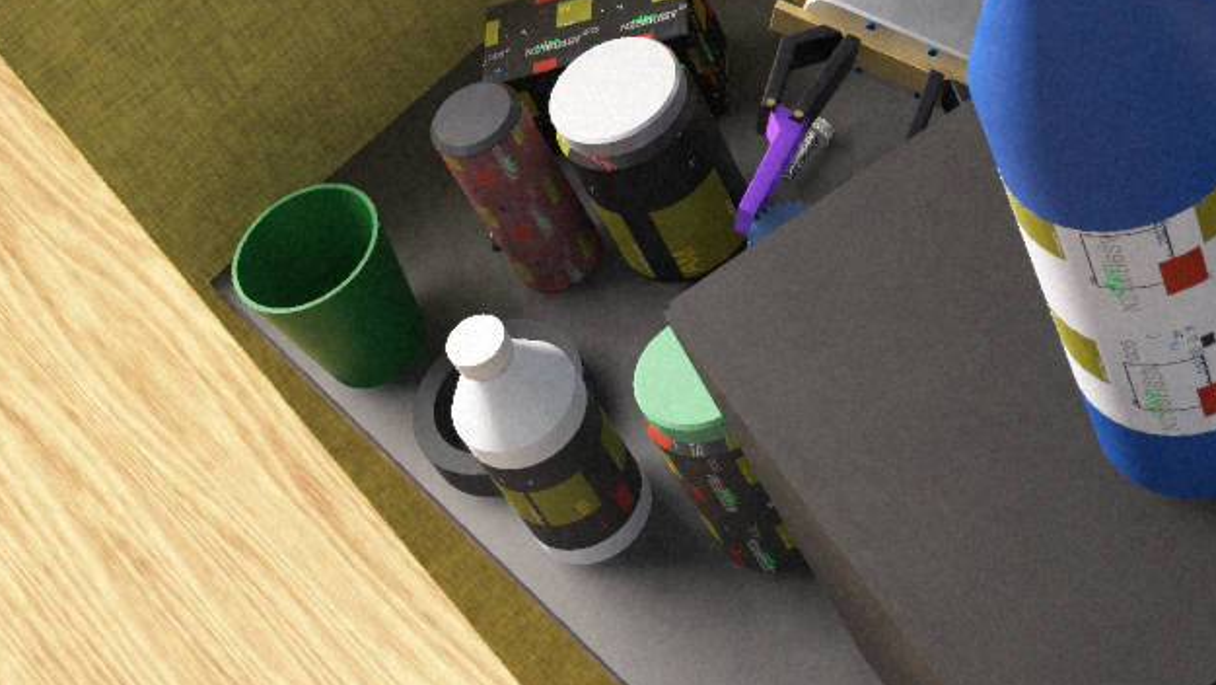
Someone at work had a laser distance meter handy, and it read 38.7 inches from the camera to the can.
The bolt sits 40.6 inches from the camera.
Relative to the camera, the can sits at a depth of 38.7 inches.
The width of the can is 1.6 inches.
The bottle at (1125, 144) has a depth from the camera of 19.6 inches.
